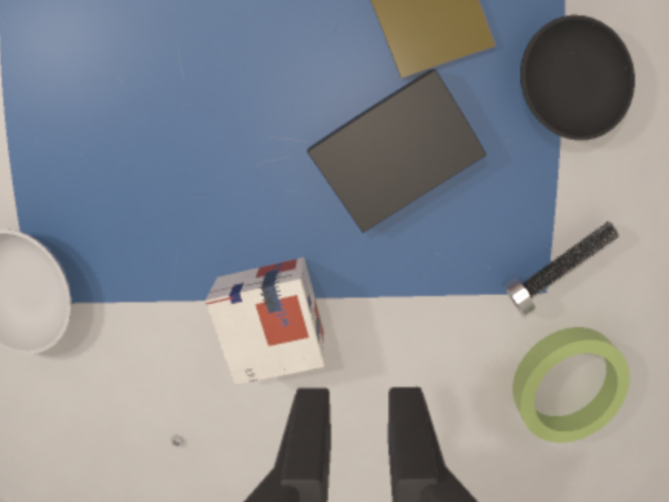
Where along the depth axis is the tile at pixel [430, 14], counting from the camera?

349 mm.

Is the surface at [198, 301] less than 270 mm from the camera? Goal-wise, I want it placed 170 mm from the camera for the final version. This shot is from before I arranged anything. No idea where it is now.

Nope.

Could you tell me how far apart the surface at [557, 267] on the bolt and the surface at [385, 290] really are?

129 mm.

